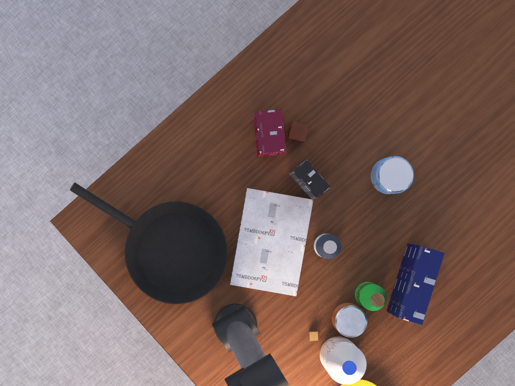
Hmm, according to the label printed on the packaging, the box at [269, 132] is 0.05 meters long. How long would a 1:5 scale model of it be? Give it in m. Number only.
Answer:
0.01
